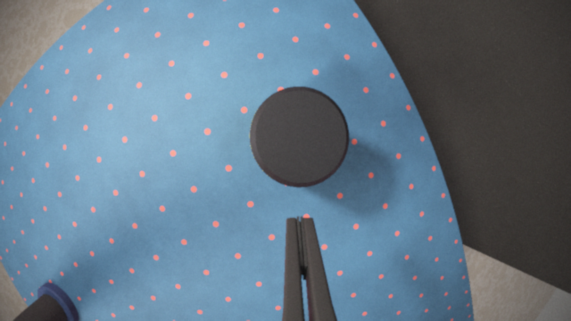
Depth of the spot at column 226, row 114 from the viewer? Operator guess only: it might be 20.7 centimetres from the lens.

Looks like 27 centimetres.

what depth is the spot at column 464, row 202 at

The spot at column 464, row 202 sits about 72 centimetres away.

